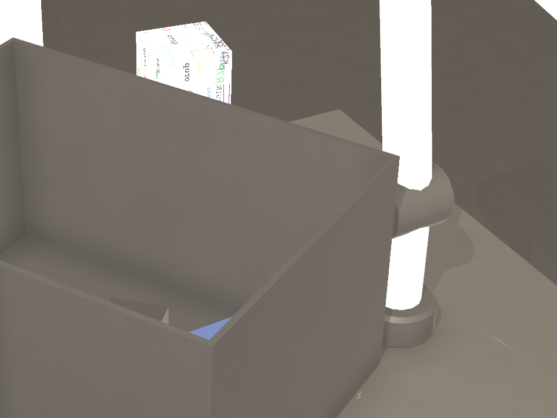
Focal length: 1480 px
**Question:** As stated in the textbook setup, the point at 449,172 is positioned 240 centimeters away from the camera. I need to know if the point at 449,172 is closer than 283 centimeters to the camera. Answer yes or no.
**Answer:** yes

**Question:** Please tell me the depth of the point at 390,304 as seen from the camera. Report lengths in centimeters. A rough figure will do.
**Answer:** The camera is 100 centimeters from the point at 390,304.

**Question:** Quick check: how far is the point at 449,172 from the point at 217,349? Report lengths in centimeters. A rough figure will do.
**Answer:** I get 169 centimeters.

